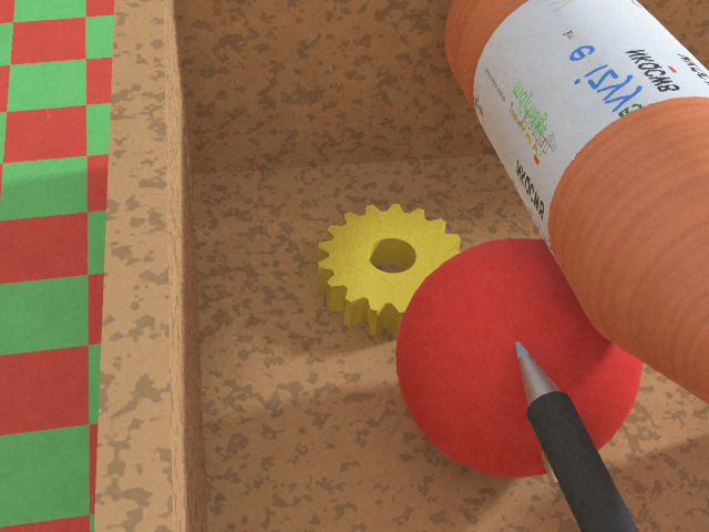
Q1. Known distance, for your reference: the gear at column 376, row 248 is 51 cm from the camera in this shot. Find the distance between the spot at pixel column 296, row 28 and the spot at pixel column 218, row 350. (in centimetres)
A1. 15.7 cm

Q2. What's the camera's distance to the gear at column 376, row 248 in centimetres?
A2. 51 cm

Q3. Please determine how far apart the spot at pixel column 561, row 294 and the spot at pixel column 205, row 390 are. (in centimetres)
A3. 17 cm

